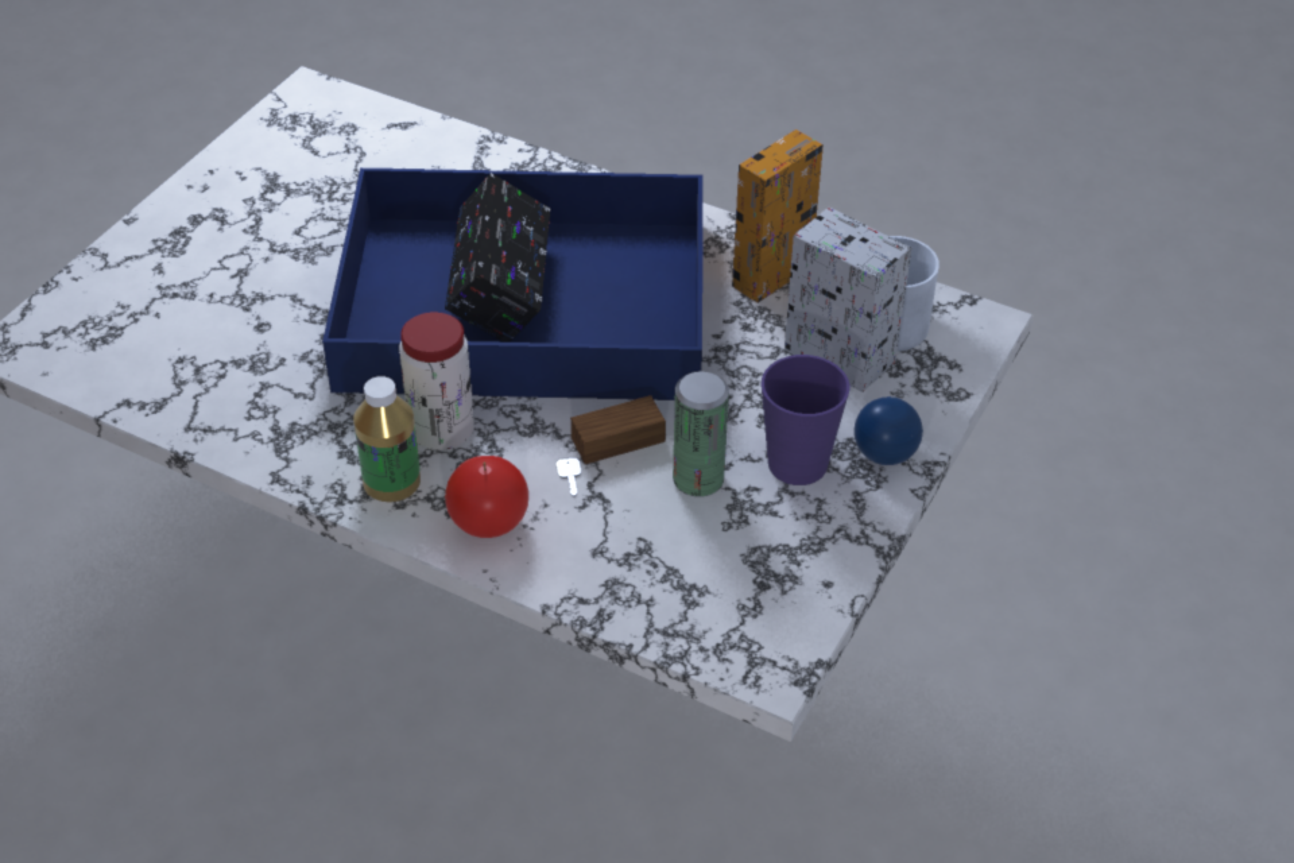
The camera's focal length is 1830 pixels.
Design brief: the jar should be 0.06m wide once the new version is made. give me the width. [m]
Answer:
roughly 0.07m
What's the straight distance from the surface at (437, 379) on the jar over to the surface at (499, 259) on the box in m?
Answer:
roughly 0.22m
